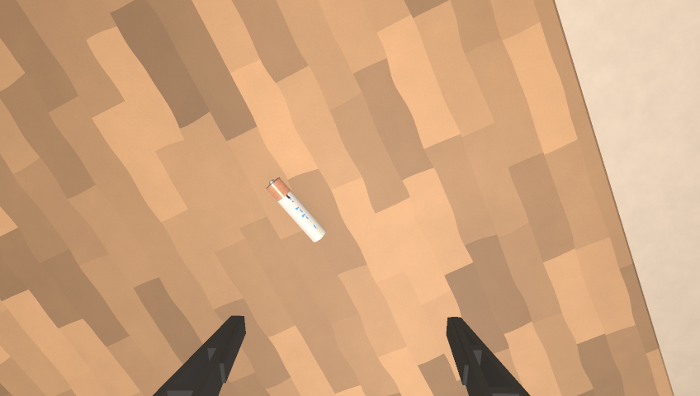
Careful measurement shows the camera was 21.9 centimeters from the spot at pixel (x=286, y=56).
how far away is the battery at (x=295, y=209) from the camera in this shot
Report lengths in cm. 23.3 centimeters
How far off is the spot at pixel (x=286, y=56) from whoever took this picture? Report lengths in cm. 21.9 centimeters
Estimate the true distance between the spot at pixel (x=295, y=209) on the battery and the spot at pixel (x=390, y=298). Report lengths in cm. 8.4 centimeters
